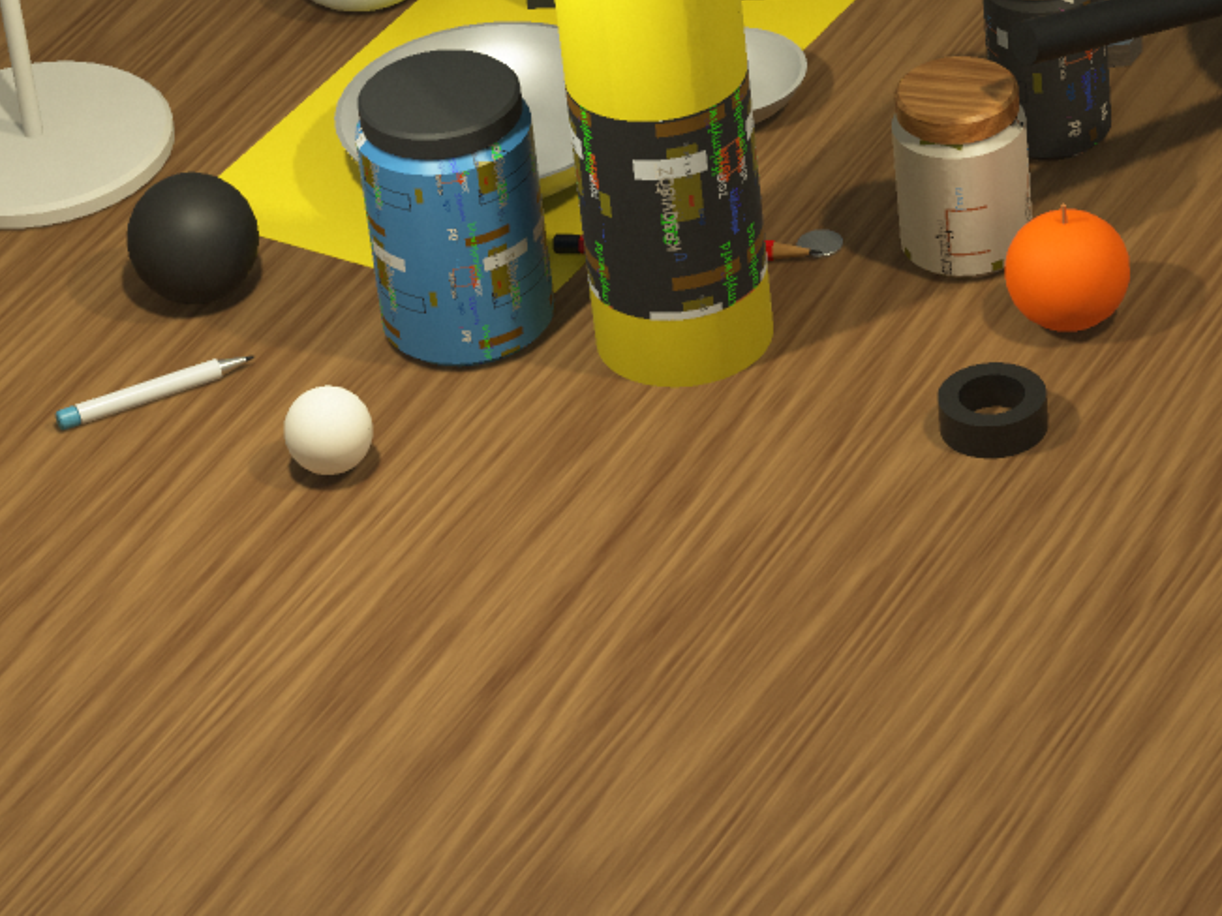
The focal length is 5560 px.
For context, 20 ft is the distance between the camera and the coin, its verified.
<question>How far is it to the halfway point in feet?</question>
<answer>10 ft.</answer>
